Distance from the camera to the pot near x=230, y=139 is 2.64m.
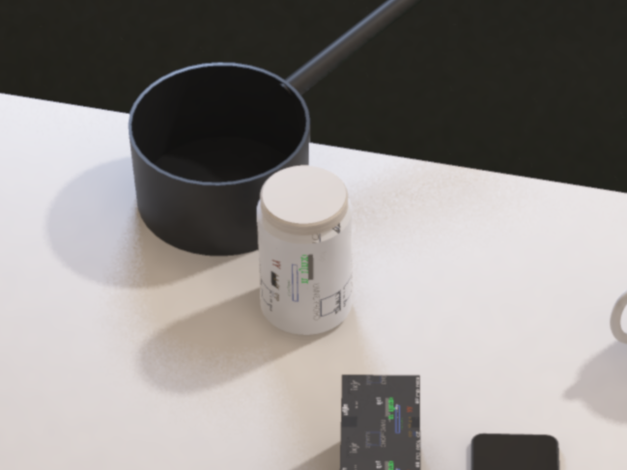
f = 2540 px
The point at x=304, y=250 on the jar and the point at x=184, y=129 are 0.32m apart.
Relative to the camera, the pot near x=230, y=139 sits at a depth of 2.64m.
